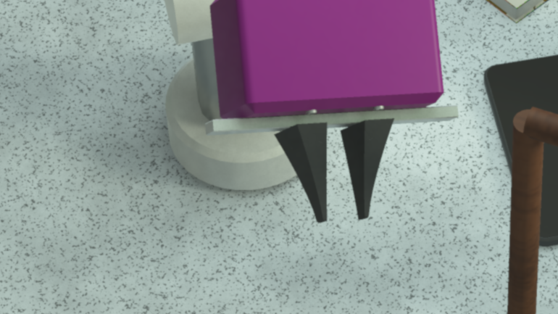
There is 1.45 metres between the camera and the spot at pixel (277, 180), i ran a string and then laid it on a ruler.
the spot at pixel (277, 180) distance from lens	1.45 metres
